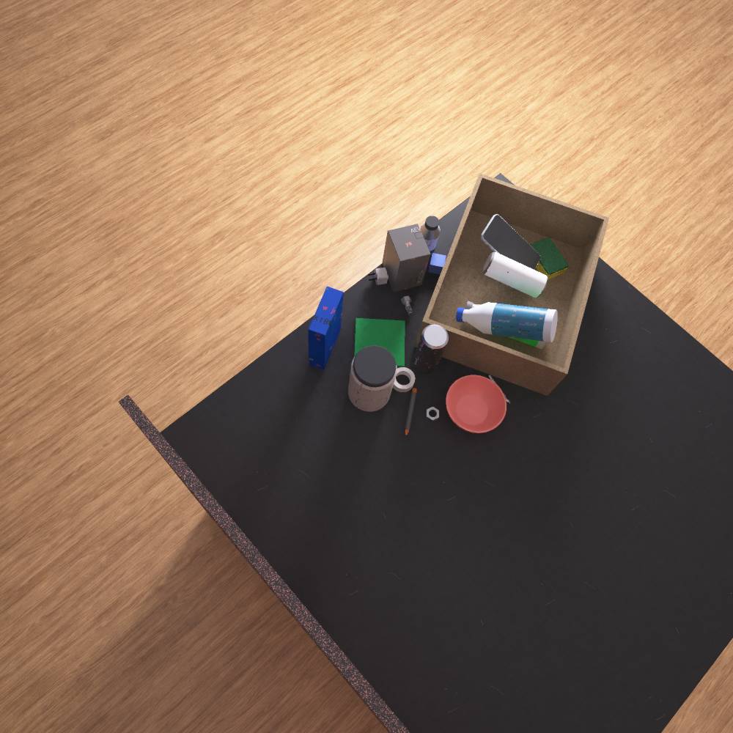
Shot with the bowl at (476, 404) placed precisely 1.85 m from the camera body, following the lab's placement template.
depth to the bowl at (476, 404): 1.85 m.
